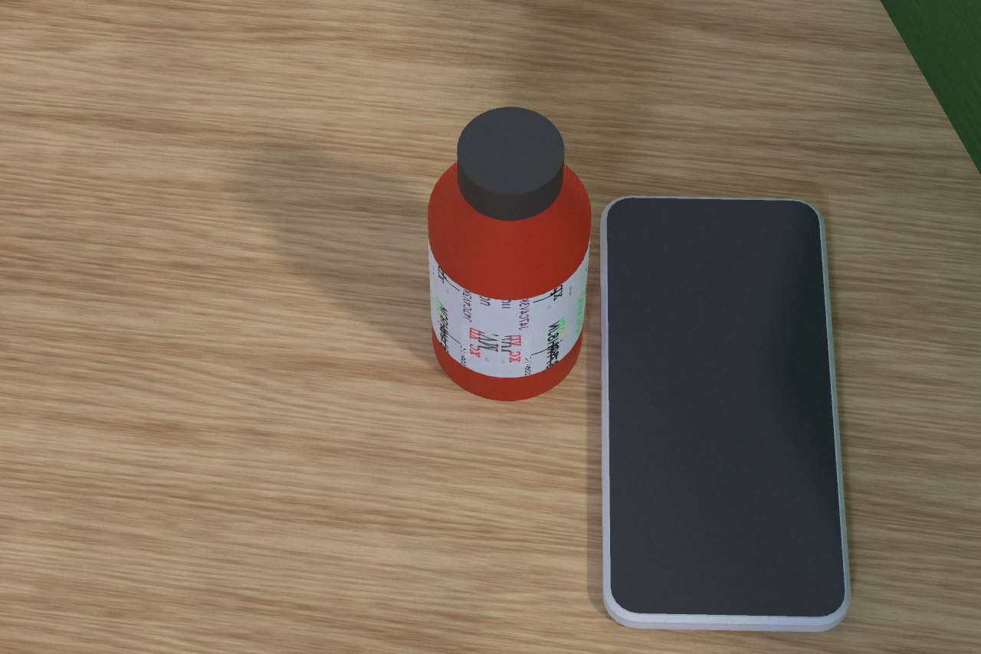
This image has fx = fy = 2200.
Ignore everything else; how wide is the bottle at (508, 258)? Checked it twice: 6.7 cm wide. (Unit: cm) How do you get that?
Physical size ≈ 6.7 cm (as stated)
There's nothing to calculate: the width is 6.7 cm.
